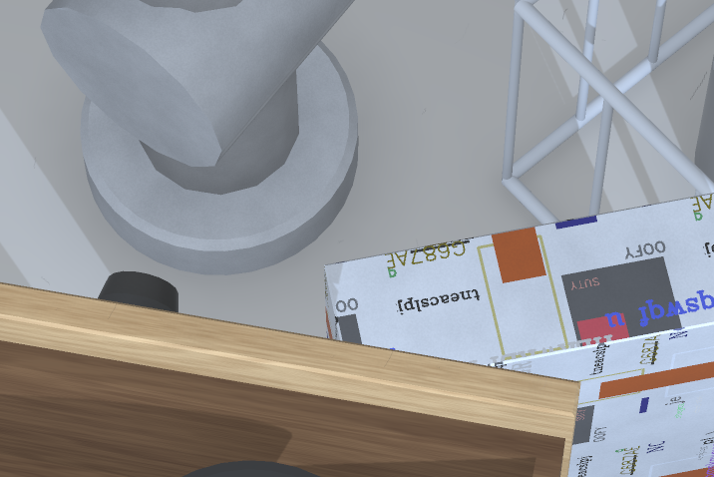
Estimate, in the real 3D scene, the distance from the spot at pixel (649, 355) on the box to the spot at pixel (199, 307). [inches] 14.3 inches
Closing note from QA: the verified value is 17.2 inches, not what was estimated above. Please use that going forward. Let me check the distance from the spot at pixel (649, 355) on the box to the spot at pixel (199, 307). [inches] 17.2 inches
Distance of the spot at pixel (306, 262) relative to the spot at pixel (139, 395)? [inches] 24.4 inches
